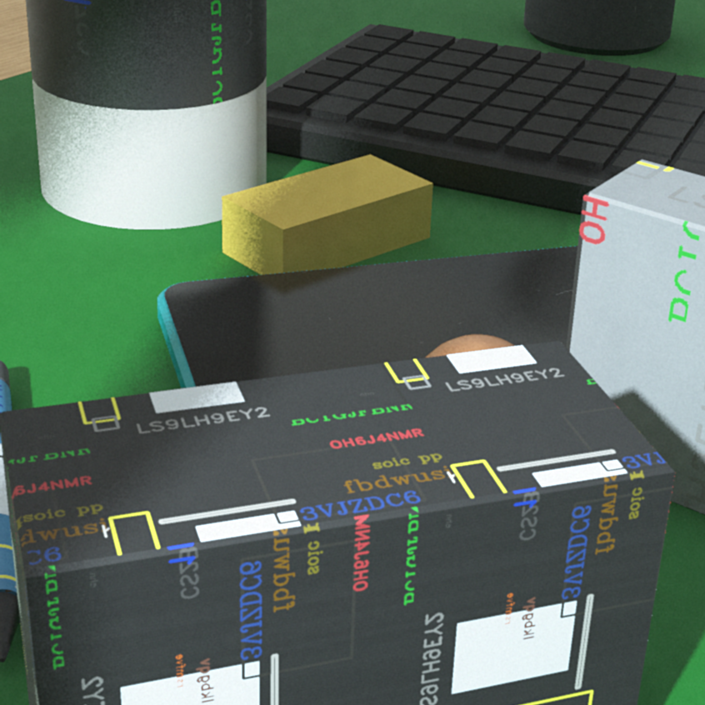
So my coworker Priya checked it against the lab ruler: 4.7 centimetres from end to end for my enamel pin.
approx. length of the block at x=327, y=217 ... 6.9 centimetres
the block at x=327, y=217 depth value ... 42.5 centimetres
